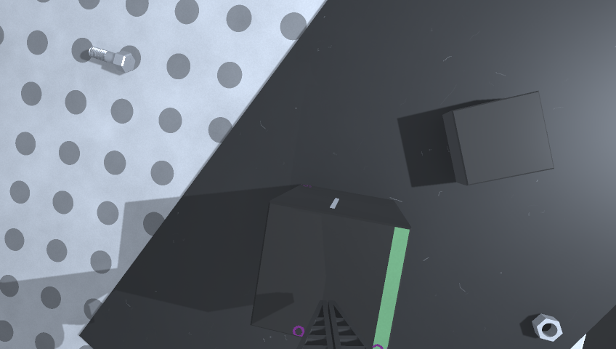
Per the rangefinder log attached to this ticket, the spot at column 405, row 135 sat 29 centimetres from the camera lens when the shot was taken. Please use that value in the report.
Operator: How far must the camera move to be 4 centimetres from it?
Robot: 25 centimetres
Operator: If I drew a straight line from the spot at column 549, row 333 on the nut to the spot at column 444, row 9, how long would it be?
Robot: 26.8 centimetres
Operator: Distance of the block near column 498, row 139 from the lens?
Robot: 25 centimetres
